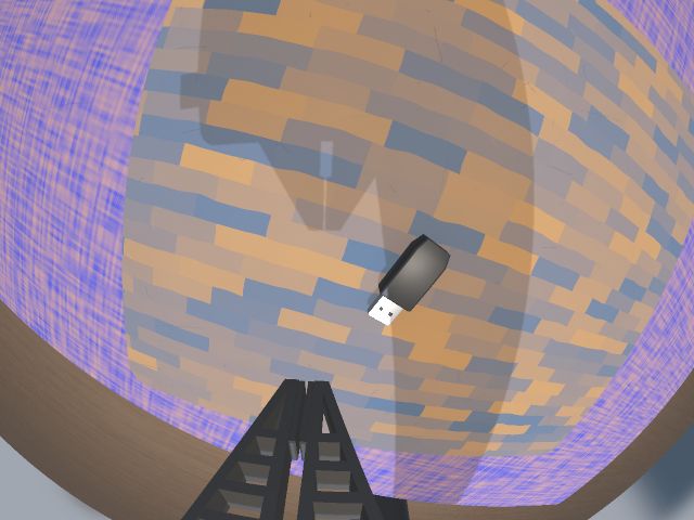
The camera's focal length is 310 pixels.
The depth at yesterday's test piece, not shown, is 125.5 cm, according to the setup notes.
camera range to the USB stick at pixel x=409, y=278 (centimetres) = 13
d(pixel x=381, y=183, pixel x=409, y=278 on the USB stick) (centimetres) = 4.1
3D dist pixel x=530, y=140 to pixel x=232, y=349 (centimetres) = 17.9
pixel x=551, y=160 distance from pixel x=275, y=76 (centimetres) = 12.7
